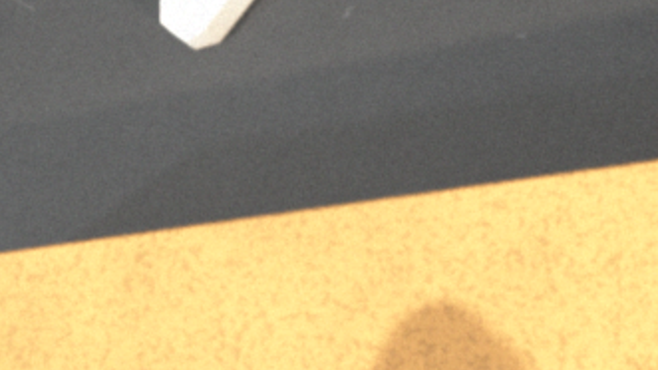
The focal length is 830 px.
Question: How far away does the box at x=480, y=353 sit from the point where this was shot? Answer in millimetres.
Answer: roughly 171 millimetres

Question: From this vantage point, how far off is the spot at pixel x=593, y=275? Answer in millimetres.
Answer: roughly 169 millimetres

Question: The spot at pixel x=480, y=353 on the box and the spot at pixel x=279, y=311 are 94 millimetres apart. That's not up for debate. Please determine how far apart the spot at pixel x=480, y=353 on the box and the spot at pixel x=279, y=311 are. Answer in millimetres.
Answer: 94 millimetres

